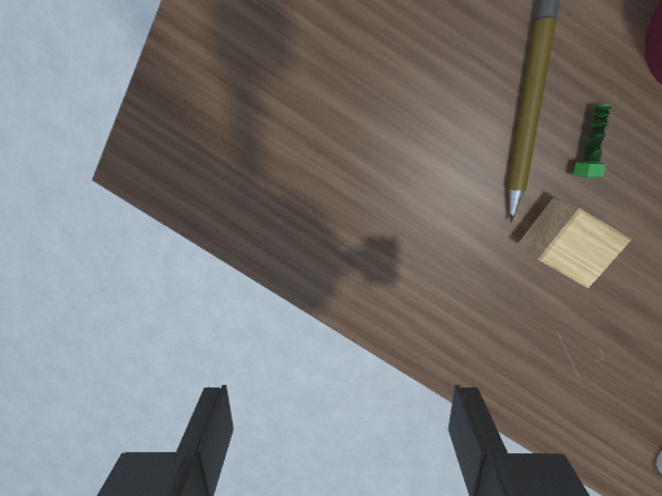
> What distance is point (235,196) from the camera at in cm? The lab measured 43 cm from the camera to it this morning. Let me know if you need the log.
43
